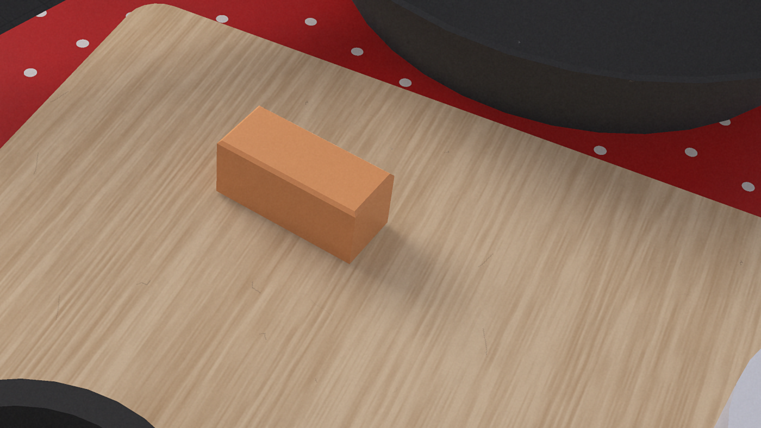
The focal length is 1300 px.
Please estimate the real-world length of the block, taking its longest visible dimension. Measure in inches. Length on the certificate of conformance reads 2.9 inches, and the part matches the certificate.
2.9 inches
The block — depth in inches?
20 inches
